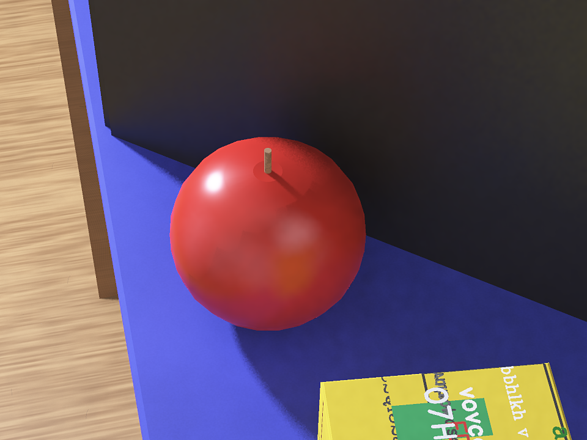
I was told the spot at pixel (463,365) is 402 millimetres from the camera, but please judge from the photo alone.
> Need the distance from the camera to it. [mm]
472
